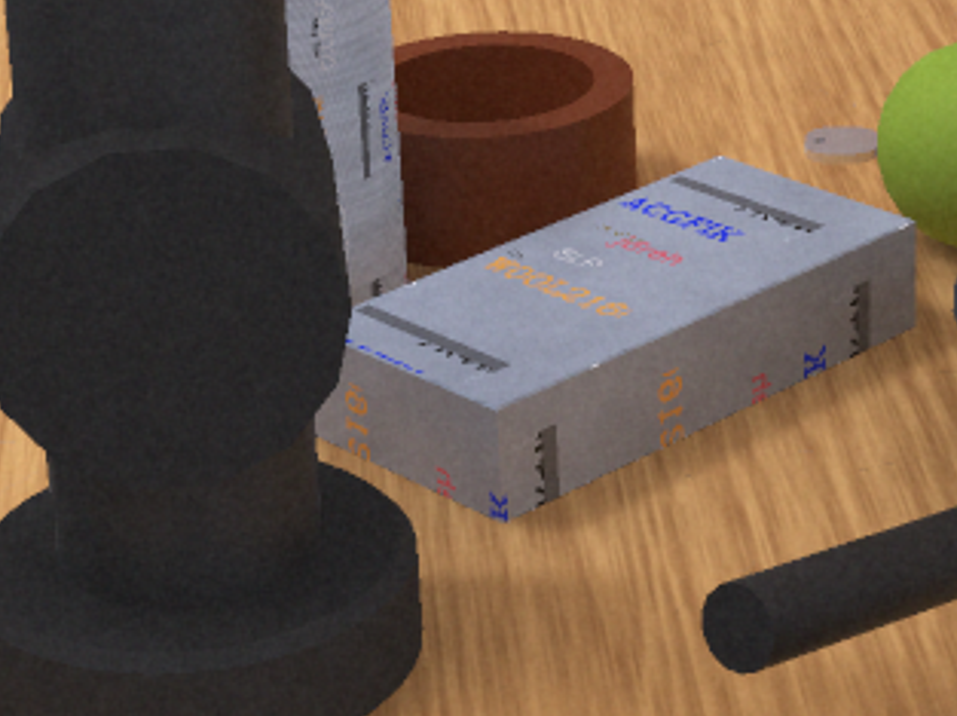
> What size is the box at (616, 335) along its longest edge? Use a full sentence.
The longest visible dimension of the box at (616, 335) is 0.194 m.
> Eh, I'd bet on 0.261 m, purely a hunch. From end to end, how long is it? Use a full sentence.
Along its longest axis, the box at (616, 335) measures 0.194 m.
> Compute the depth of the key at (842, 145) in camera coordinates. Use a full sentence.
Measured from the camera, the key at (842, 145) is 1.254 m away.
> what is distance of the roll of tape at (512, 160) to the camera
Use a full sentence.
The depth of the roll of tape at (512, 160) is 1.166 m.
